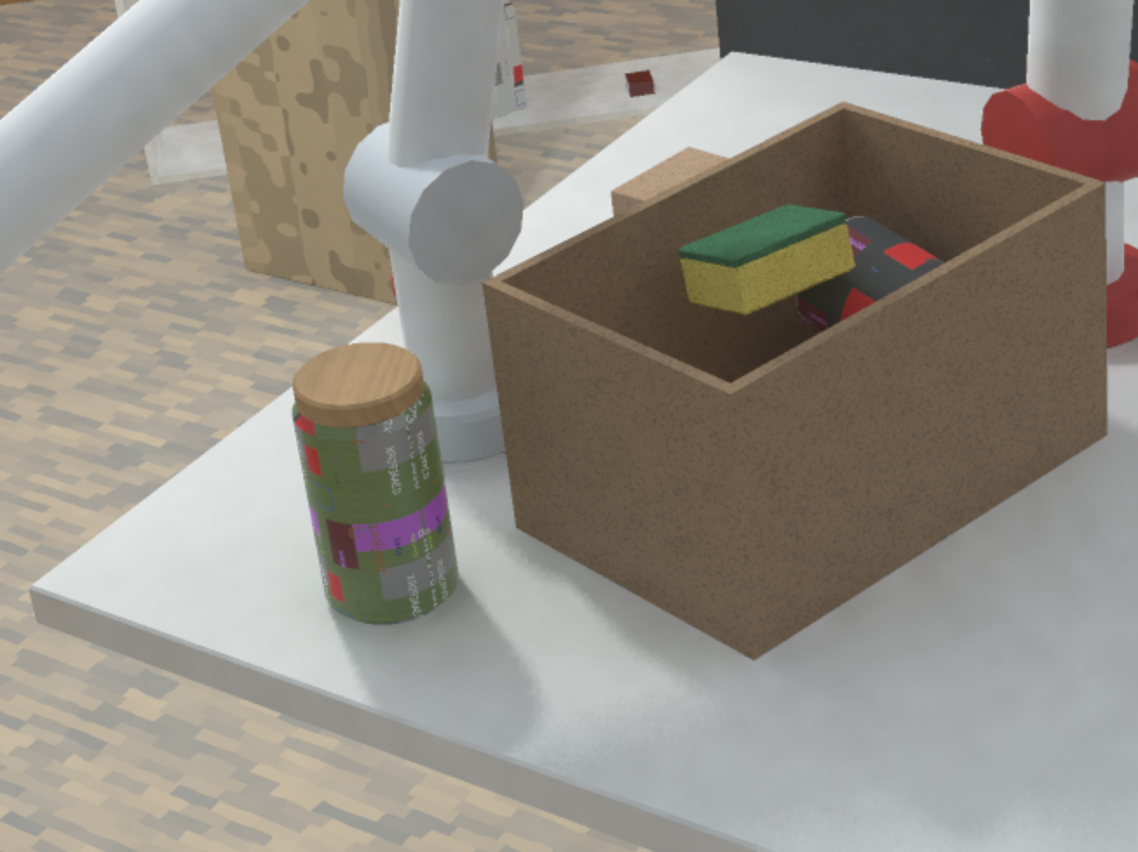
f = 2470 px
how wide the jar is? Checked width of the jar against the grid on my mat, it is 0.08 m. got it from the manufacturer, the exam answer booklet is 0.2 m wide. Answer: 0.08 m.
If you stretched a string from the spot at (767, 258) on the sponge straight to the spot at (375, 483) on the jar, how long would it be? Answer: 0.27 m.
